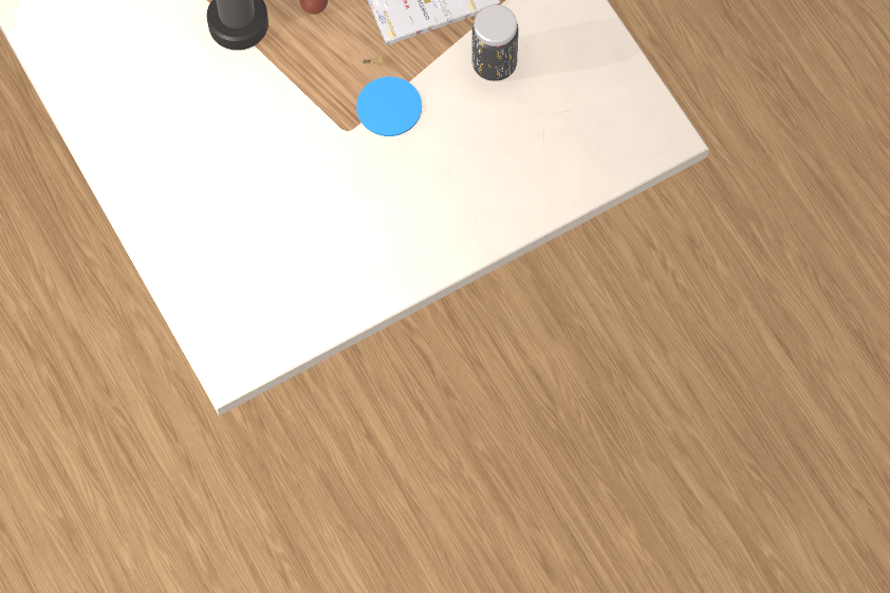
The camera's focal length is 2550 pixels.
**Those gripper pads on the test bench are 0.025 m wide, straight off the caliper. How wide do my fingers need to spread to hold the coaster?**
0.09 m.

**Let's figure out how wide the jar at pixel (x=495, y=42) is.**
0.06 m.

